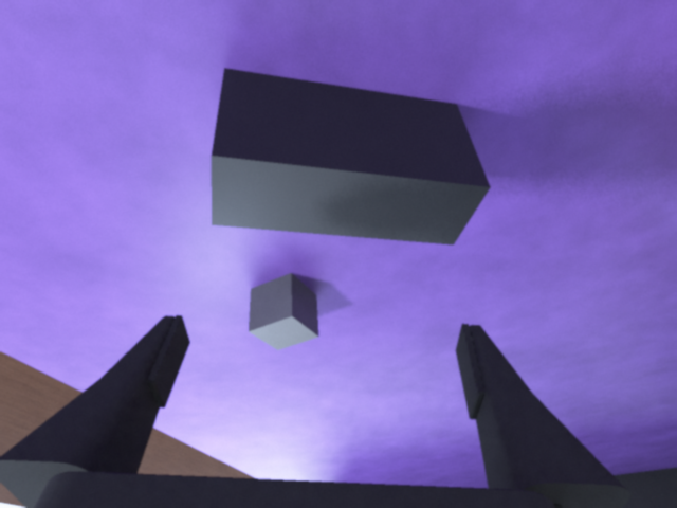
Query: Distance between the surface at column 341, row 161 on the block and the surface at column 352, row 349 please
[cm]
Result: around 29.8 cm
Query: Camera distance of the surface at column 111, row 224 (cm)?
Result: around 28.7 cm
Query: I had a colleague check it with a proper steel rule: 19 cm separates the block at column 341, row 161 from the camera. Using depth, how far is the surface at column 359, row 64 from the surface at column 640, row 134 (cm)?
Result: around 17.6 cm
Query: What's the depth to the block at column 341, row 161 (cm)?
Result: 19 cm
